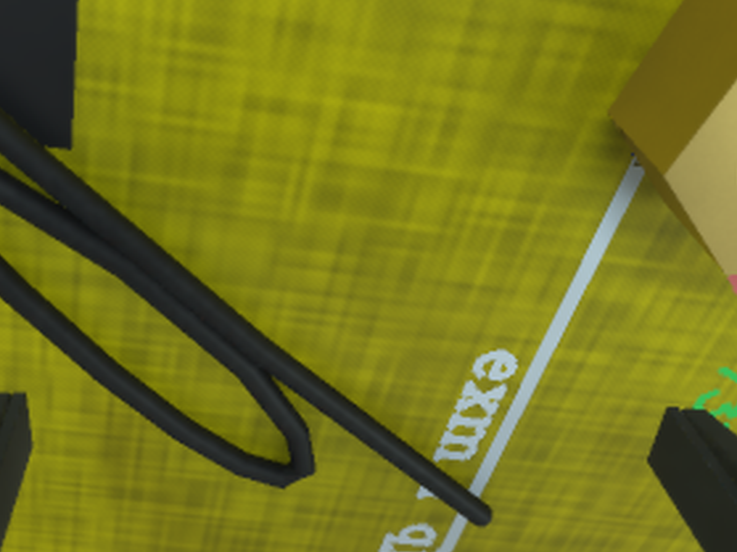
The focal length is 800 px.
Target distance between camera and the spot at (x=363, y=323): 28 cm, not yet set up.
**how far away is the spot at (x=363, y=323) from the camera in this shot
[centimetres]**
15.3 cm

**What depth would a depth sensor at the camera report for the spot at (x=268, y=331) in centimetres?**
15.1 cm

